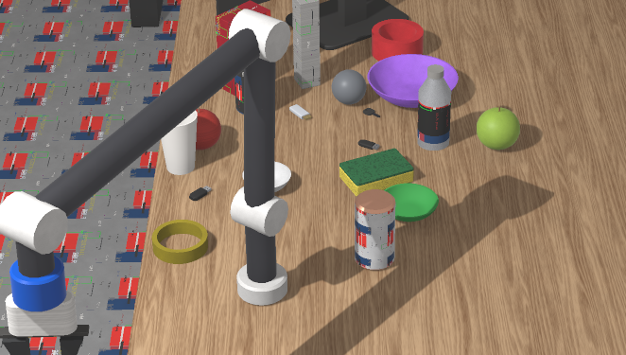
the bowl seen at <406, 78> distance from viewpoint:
3.1 meters
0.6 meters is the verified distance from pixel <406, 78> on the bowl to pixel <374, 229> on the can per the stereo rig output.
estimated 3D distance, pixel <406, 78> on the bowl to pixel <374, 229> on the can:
0.6 meters
